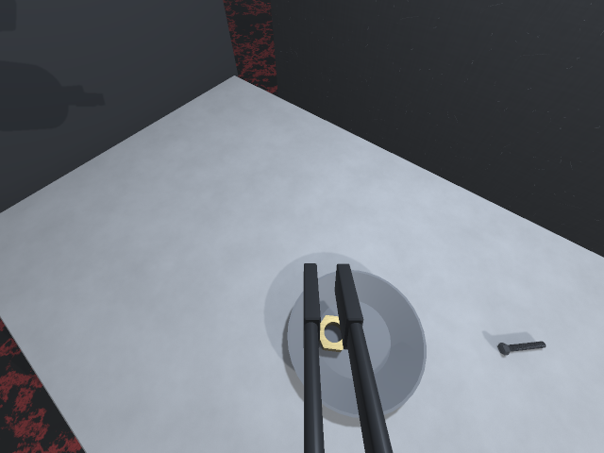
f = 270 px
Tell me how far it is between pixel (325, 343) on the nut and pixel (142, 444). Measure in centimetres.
roughly 22.5 centimeters
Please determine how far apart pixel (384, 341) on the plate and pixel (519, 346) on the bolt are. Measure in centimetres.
roughly 16.6 centimeters
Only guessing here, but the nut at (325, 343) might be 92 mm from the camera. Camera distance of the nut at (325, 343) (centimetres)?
roughly 32 centimeters
